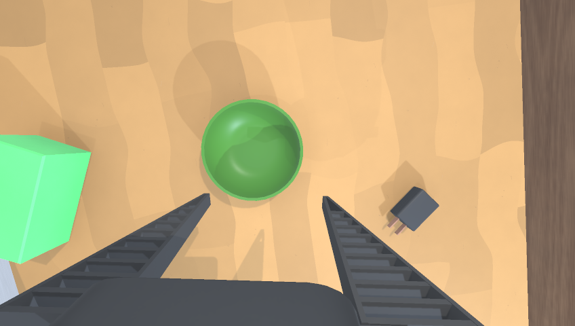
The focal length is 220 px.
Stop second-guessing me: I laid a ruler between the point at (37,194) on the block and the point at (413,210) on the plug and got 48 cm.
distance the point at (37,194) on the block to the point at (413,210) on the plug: 48 cm
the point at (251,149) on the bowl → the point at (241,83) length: 9 cm
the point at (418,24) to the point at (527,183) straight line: 83 cm
